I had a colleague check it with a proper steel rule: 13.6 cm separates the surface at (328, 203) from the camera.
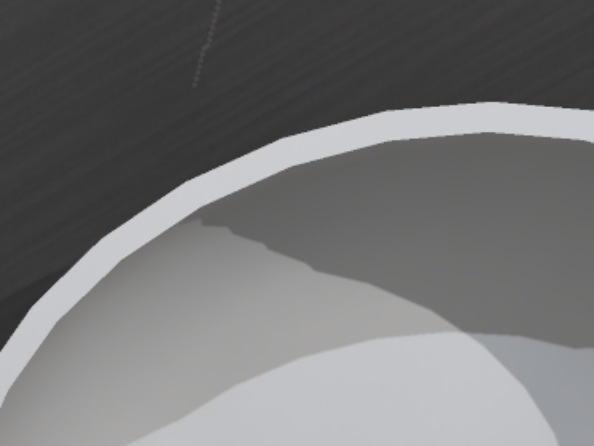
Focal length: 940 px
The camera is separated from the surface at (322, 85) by 14.4 cm.
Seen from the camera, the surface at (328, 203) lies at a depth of 13.6 cm.
